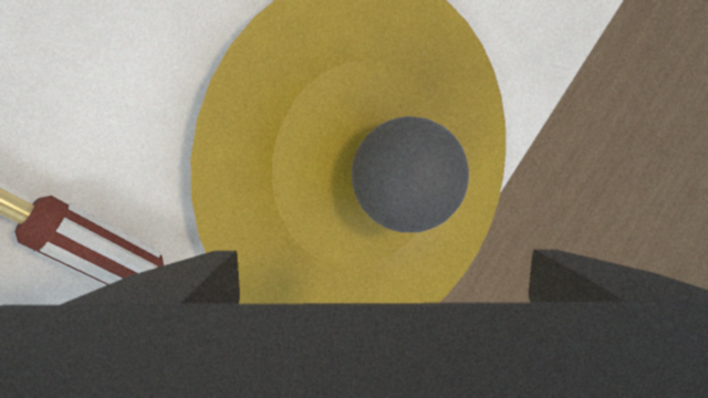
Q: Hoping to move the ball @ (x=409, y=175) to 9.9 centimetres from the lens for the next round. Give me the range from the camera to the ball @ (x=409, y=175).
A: 24.7 centimetres
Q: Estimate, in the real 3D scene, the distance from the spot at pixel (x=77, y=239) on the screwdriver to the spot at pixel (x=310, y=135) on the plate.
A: 12 centimetres
